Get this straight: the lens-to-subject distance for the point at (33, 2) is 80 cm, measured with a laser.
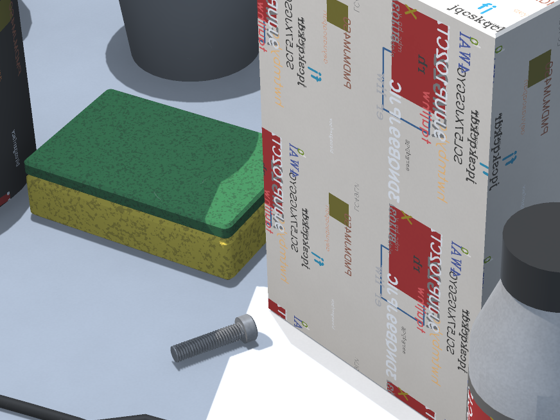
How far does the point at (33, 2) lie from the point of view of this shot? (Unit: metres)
0.8 m
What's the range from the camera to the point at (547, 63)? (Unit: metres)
0.497 m
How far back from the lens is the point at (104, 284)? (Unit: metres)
0.636 m
